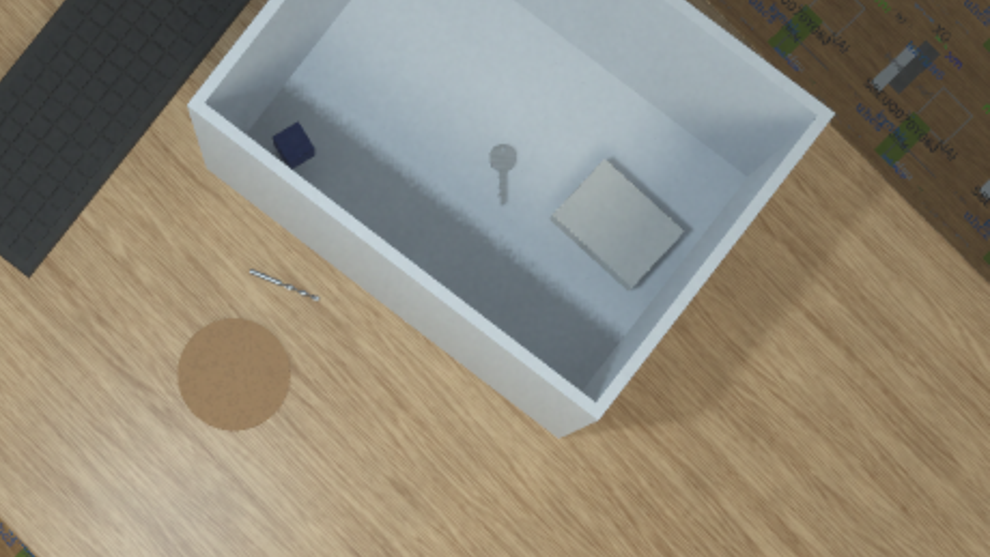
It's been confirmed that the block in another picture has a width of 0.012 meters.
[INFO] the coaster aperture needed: 0.1 meters
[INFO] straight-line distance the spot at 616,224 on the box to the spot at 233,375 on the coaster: 0.37 meters
